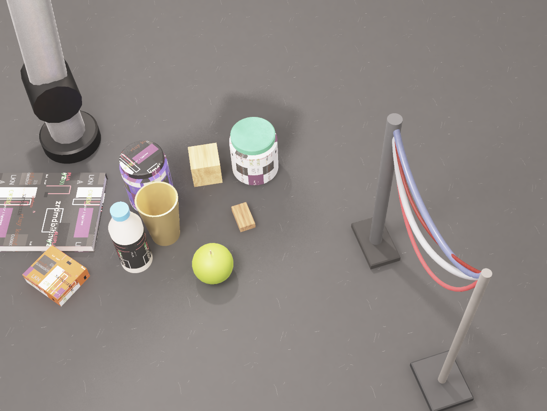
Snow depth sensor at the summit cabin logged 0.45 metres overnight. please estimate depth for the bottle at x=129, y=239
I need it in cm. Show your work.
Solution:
Real span ~ 5.4 cm
Edges: (113, 242), (144, 231)
Span in pixels = sqrt((144 - 113)**2 + (242 - 231)**2) = 33 px
Focal length ~ 740 px
Depth = focal length * real span / span in pixels = 740 * 5.4 / 33 = 121.1 cm
